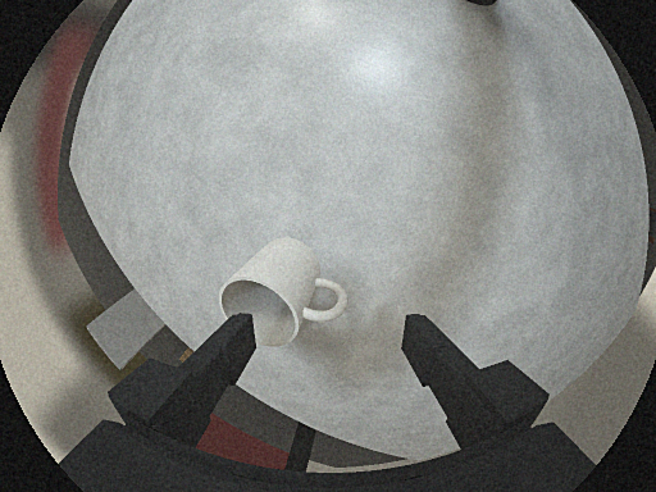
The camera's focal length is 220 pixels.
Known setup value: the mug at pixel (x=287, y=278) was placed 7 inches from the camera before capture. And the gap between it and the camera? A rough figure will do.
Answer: That's 7 inches.
